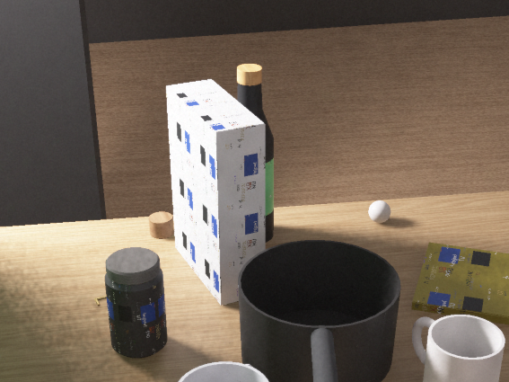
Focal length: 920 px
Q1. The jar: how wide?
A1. 5.8 cm

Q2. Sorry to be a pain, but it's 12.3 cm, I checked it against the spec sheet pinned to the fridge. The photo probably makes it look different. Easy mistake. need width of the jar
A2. 12.3 cm

